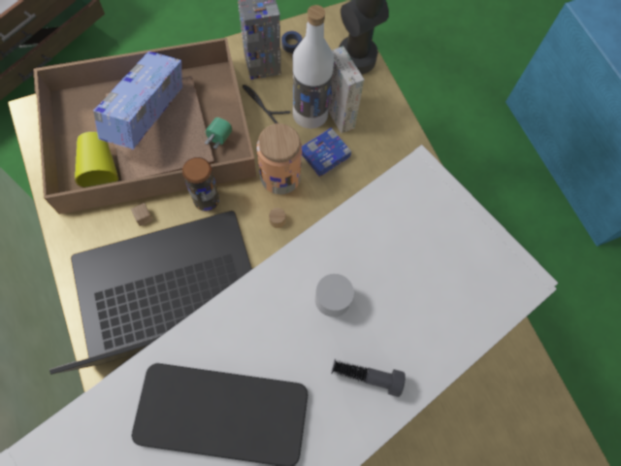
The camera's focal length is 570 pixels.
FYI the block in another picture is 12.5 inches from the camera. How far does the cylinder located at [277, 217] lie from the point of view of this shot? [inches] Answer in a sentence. It's 43.6 inches away.
